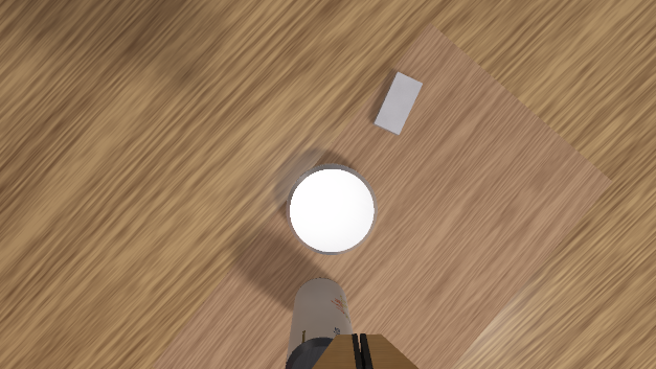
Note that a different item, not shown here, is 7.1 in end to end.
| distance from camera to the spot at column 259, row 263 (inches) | 15.7 |
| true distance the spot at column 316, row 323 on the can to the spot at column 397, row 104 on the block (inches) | 8.3 |
